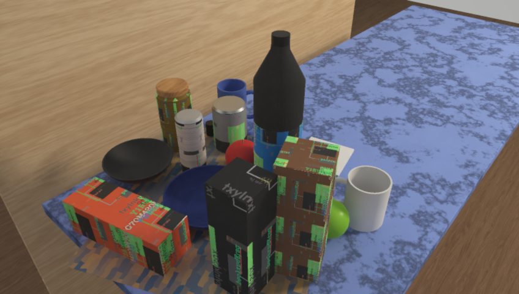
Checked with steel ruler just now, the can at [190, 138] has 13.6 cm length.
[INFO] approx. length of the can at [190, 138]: 13.6 cm
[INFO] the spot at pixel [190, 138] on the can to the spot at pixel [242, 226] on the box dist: 36.9 cm
